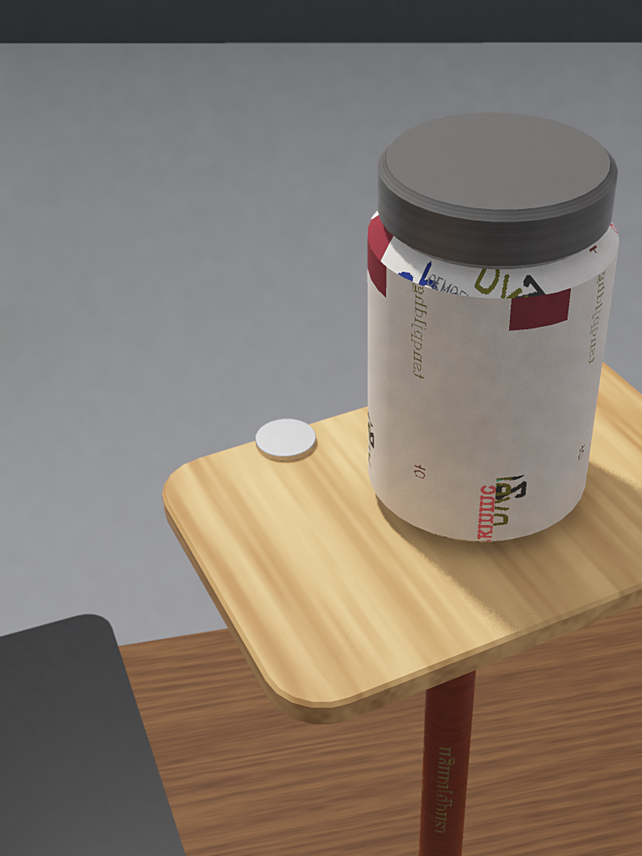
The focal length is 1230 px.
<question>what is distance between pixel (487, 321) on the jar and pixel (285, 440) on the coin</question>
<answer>0.101 m</answer>
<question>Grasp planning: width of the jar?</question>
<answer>I'd say 0.059 m.</answer>
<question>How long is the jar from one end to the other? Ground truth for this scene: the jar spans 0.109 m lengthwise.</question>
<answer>It's 0.109 m long.</answer>
